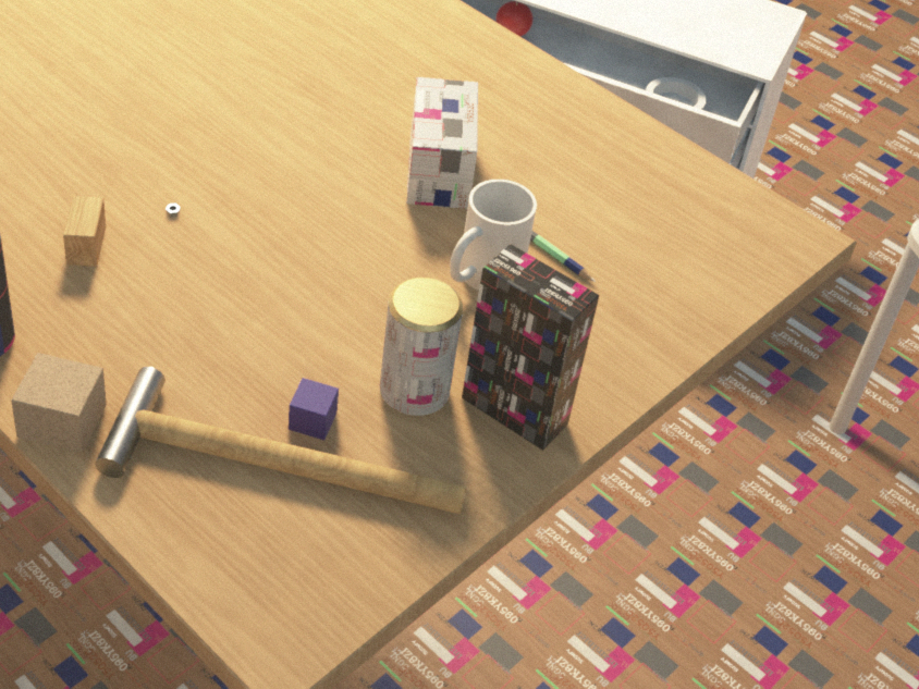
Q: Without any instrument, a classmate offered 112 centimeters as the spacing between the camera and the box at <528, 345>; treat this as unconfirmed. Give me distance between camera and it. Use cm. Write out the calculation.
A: True size ≈ 10.1 cm
Endpoints: (472, 333), (583, 361)
Size in the image = sqrt((583 - 472)^2 + (361 - 333)^2) = 114 px
Focal length ≈ 1490 px
Depth = focal length * true size / size in the image = 1490 * 10.1 / 114 = 132.0 cm
